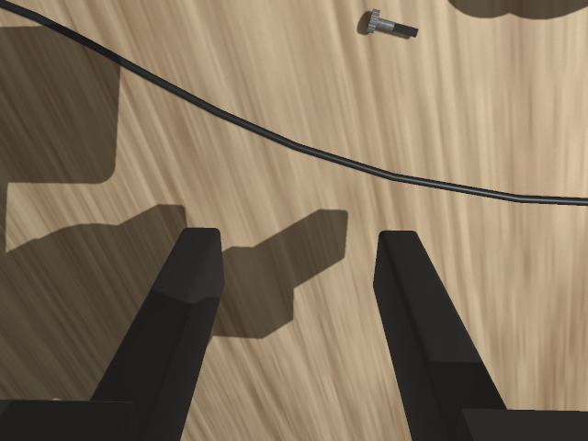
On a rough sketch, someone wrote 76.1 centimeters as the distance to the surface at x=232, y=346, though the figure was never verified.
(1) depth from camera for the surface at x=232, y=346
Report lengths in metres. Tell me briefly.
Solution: It's about 0.22 m away.
